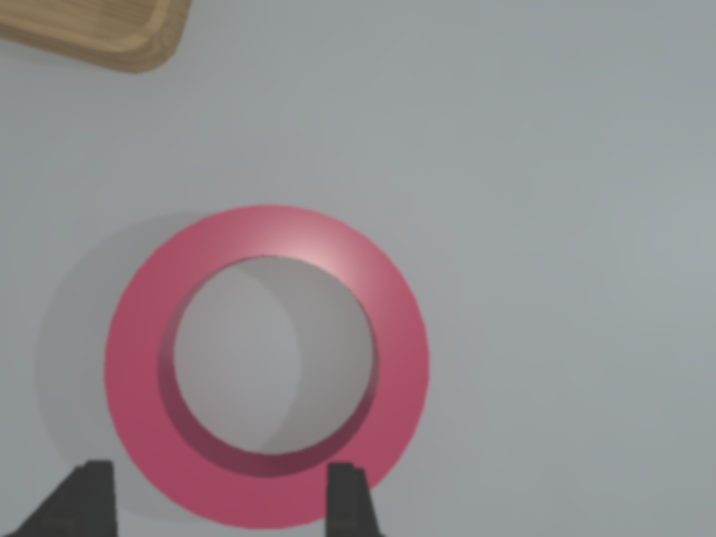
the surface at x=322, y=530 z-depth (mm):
221
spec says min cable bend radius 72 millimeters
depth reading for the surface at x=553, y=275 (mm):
227
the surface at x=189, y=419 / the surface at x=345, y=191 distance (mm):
104
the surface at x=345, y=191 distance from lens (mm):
220
